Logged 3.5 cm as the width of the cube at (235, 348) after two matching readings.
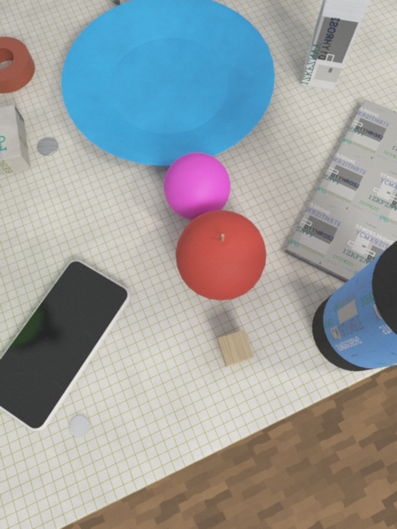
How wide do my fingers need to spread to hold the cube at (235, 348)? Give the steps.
Real size ≈ 3.5 cm, as given
There's nothing to calculate: the width is 3.5 cm.
